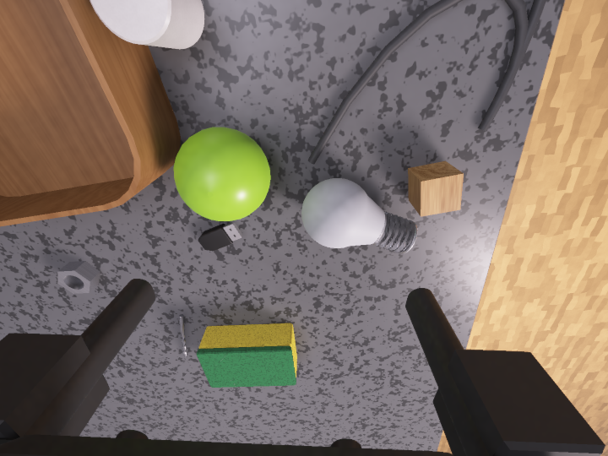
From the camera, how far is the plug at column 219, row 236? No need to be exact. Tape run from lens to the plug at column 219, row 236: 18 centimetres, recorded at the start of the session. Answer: 18 centimetres
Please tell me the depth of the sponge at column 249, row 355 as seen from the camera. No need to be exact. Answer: approximately 21 centimetres
